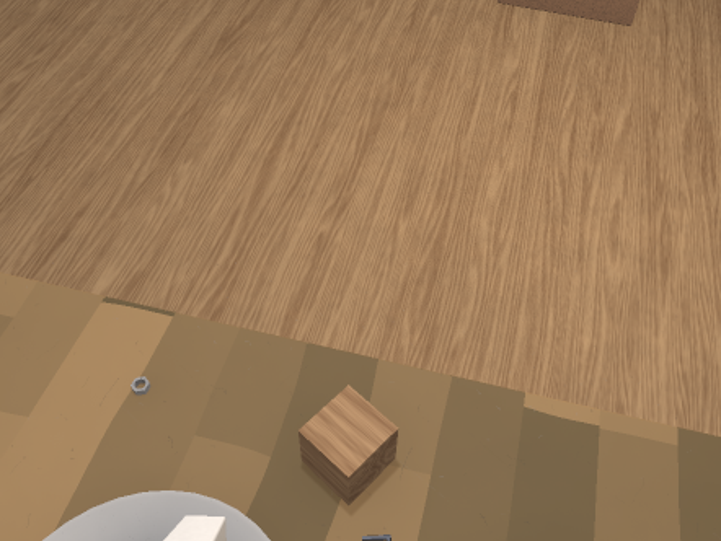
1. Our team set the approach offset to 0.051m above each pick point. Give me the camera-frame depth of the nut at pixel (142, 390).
approx. 0.474m
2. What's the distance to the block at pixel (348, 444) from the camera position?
approx. 0.416m
